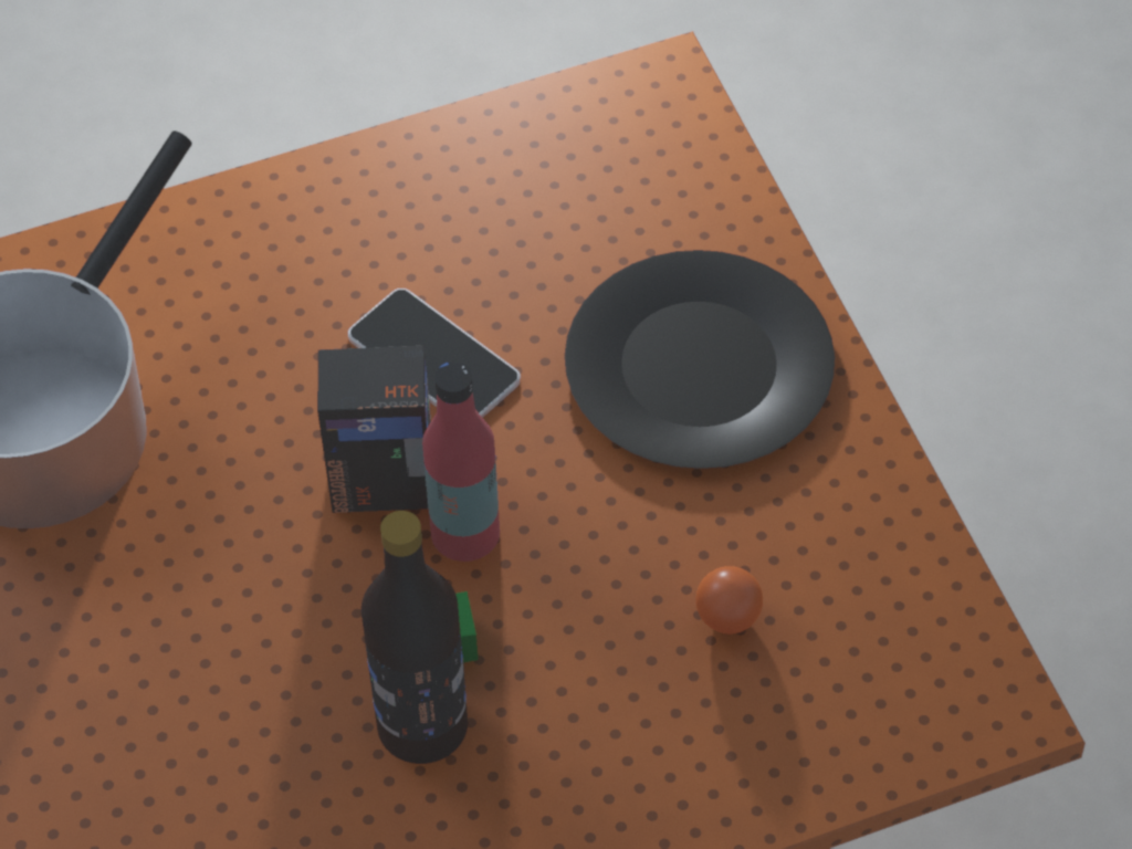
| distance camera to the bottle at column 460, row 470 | 8ft |
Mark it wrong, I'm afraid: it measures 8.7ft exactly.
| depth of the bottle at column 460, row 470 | 8.7ft |
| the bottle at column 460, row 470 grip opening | 0.2ft |
